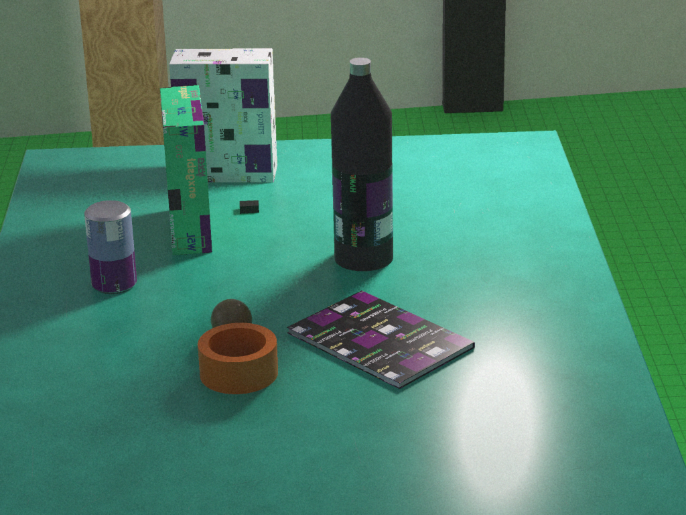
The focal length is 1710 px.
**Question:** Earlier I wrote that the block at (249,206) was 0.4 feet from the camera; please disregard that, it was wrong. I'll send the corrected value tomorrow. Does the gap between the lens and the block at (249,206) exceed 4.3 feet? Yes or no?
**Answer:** yes

